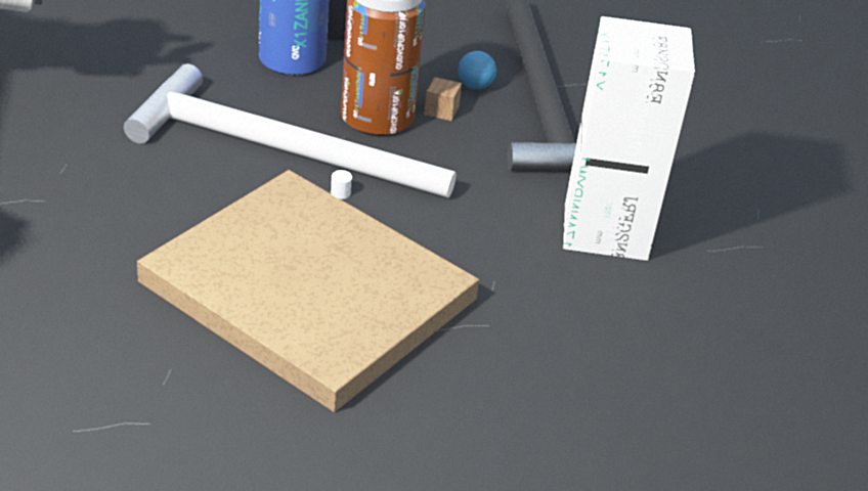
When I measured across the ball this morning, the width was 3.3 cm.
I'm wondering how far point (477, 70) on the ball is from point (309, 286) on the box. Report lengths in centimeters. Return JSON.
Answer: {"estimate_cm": 32.9}
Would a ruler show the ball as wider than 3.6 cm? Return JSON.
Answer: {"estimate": false}
